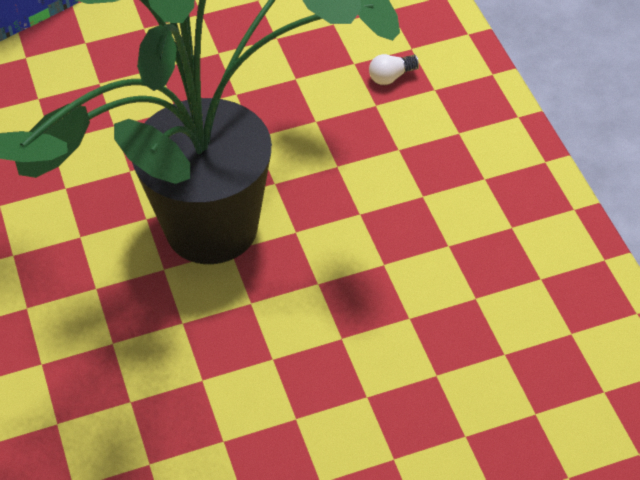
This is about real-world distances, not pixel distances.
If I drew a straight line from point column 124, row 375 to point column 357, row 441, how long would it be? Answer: 15.5 cm.
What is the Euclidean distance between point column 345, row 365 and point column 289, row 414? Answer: 5 cm.
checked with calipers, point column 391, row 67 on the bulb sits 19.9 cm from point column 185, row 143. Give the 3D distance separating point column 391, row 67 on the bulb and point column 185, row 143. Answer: 19.9 cm.
